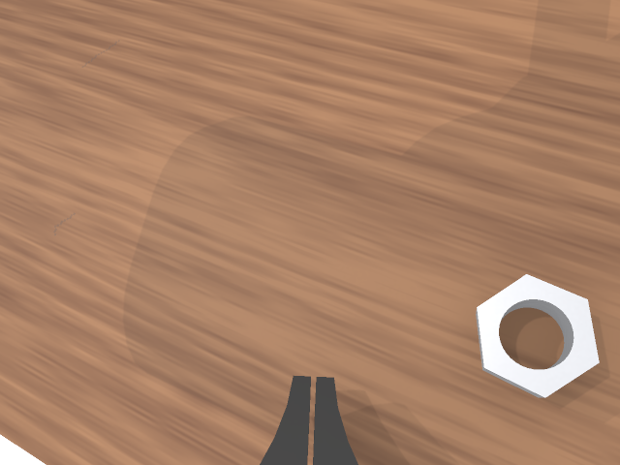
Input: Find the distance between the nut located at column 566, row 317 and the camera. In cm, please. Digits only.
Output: 9.9
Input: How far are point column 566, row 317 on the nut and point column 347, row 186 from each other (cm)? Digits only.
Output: 5.4
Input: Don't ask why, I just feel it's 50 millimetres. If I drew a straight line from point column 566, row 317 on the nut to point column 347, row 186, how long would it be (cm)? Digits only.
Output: 5.4
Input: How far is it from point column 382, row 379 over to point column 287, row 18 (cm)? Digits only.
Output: 9.6
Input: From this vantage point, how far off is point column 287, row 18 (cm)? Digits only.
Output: 14.6
